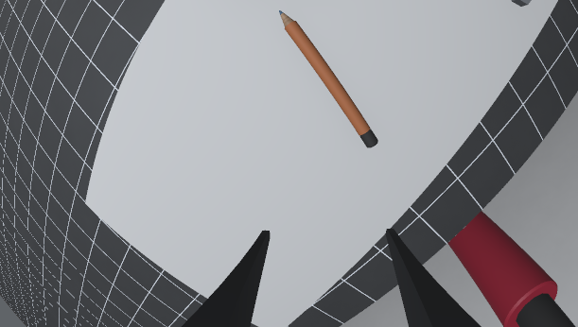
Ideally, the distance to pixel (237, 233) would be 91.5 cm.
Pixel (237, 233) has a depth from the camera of 22.7 cm.
